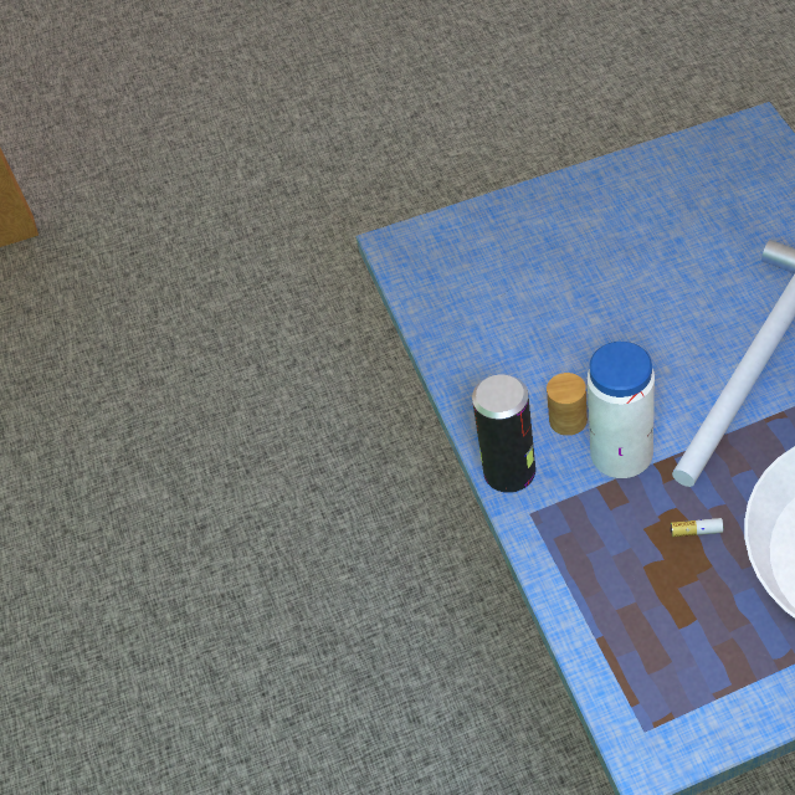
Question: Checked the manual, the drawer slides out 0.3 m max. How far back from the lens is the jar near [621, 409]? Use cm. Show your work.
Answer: True span ≈ 6.0 cm
Opposite edges: (589, 409), (652, 409)
Span in pixels = 652 - 589 = 63 px
Focal length ≈ 1400 px
Depth = focal length * true span / span in pixels = 1400 * 6.0 / 63 = 133.3 cm
